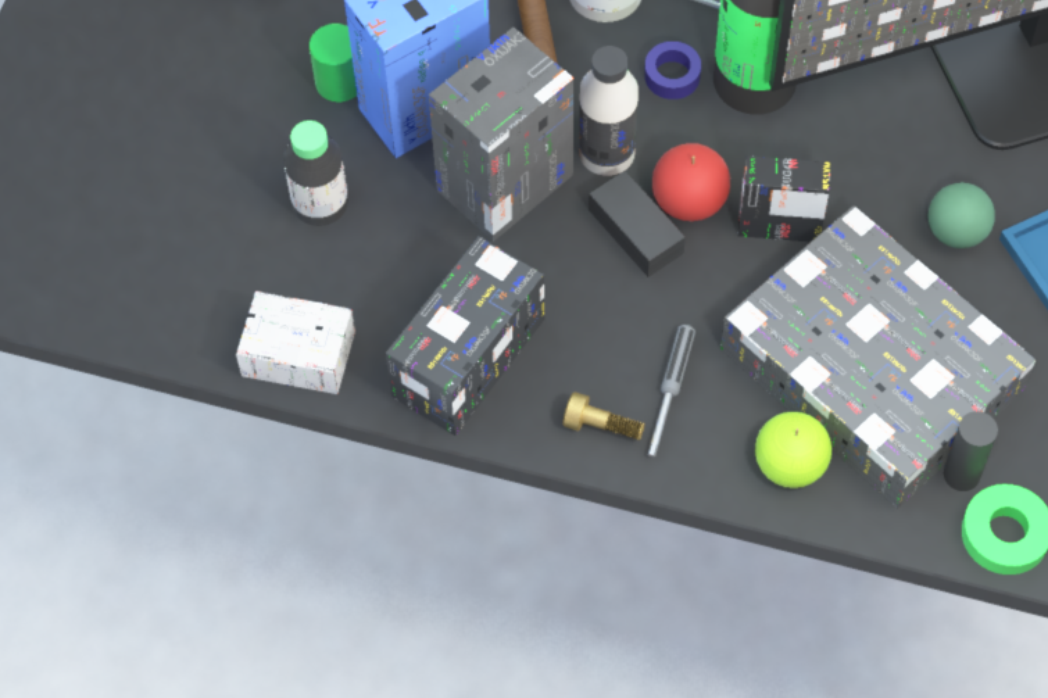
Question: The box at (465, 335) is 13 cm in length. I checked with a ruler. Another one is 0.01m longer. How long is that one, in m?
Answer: 0.14m

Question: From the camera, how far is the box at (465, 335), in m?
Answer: 1.65m

